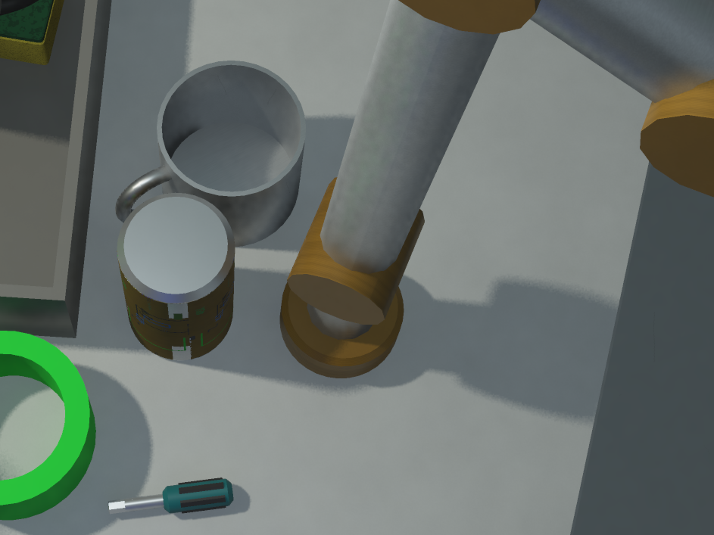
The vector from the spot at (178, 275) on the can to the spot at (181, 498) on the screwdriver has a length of 14.8cm.
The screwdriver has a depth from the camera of 91.7cm.
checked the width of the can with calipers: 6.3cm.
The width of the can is 6.3cm.
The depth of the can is 85.5cm.
